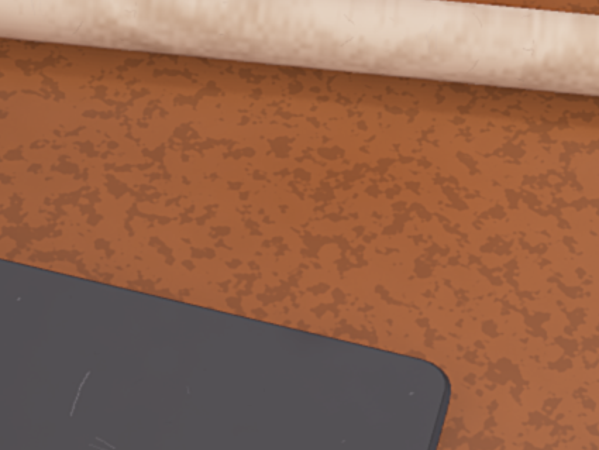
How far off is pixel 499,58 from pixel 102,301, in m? That's roughly 0.152 metres.
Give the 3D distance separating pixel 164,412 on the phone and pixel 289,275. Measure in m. Approximately 0.069 metres.
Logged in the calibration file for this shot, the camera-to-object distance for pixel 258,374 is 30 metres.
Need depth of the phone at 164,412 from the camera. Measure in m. 0.67 metres.
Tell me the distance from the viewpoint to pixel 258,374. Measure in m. I think there's been a mix-up: it looks like 0.682 metres, not 30 metres.
